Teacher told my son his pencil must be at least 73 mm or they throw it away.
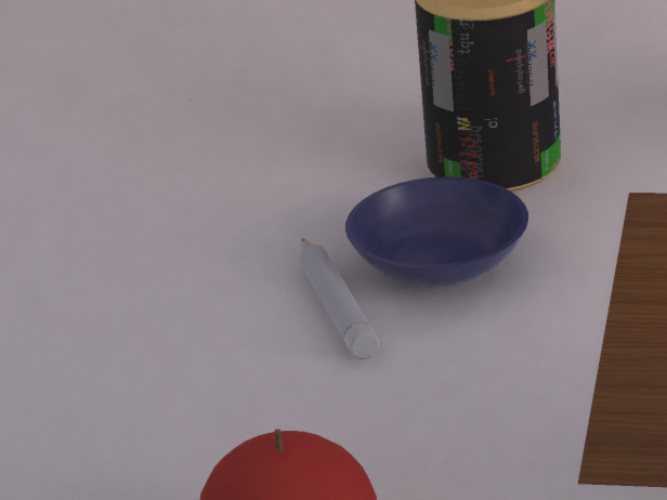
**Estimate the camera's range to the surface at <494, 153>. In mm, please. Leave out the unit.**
1302

